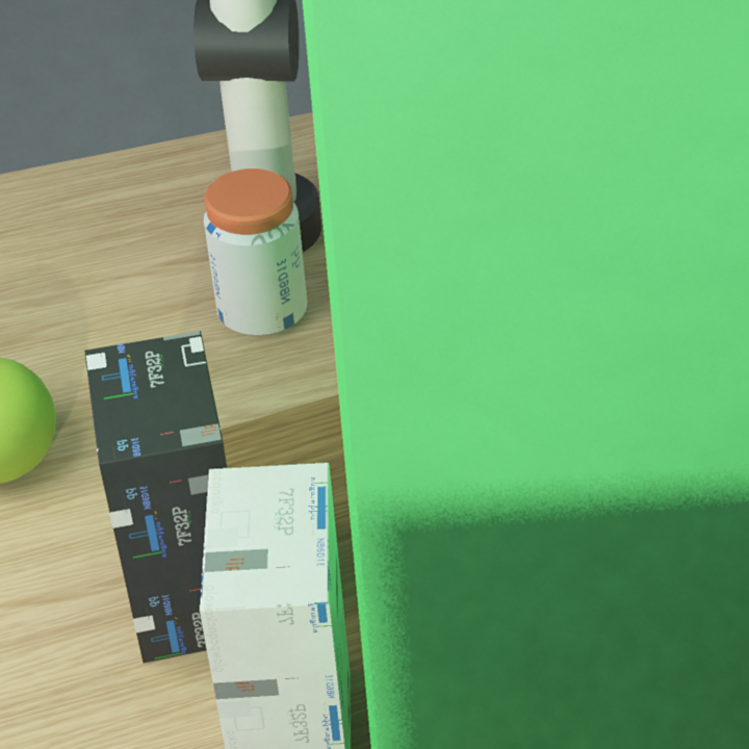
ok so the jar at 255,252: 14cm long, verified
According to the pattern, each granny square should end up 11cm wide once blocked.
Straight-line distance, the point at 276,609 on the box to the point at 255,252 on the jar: 49cm.
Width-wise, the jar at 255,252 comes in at 7cm.
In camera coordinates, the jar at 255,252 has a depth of 146cm.
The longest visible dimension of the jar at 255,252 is 14cm.
